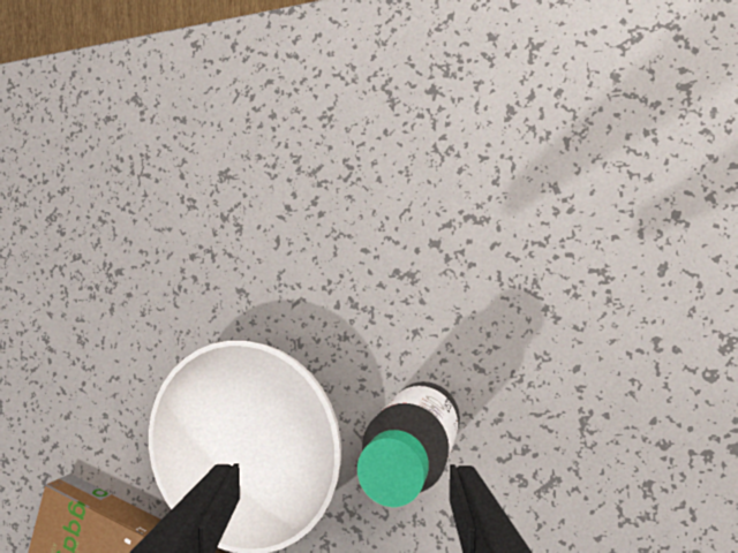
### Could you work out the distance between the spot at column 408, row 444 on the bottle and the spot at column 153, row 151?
about 0.28 metres

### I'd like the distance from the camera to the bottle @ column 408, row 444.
about 0.225 metres

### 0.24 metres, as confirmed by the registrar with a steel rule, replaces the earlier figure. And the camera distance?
0.24 metres

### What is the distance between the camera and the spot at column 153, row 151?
about 0.397 metres

